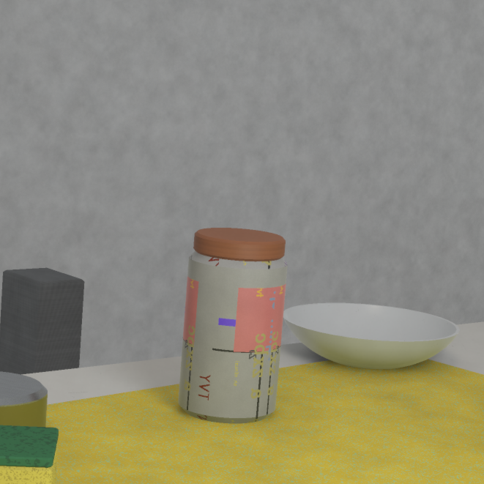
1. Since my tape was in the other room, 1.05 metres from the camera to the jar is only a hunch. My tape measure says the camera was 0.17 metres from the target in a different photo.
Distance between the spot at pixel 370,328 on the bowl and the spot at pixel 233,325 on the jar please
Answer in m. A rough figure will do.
It's about 0.35 metres.
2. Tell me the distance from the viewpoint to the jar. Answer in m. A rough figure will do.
Maybe 1.12 metres.
